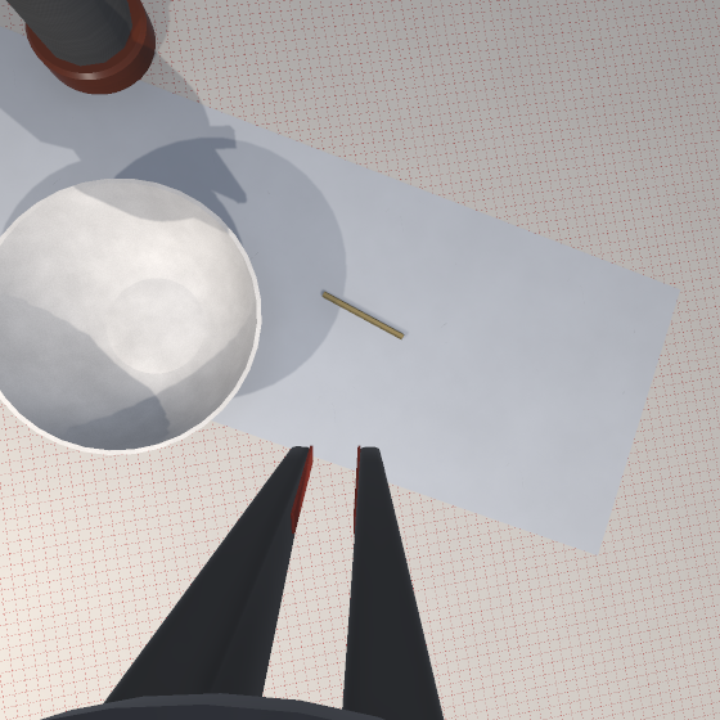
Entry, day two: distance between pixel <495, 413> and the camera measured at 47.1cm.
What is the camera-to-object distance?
47.1cm.
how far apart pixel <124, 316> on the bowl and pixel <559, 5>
About 60.7cm.
